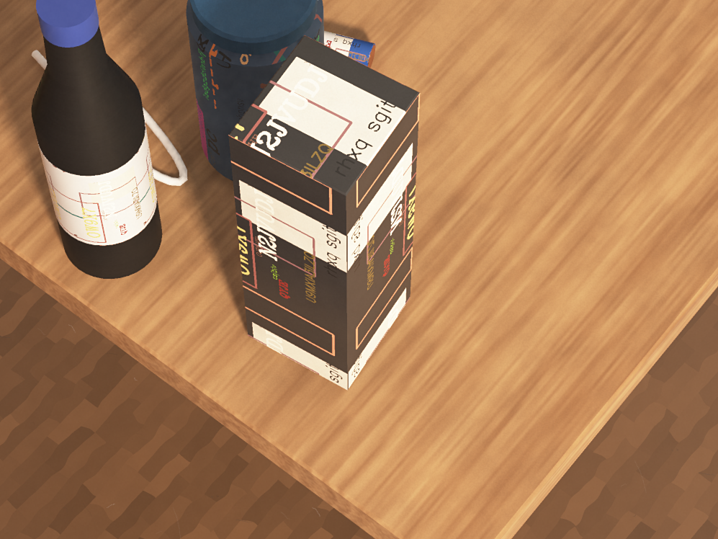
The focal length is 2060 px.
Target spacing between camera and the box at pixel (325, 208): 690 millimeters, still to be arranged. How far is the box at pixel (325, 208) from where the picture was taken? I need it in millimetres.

The box at pixel (325, 208) sits about 1026 millimeters away.

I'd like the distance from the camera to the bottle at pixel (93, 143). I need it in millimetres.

Around 1103 millimeters.

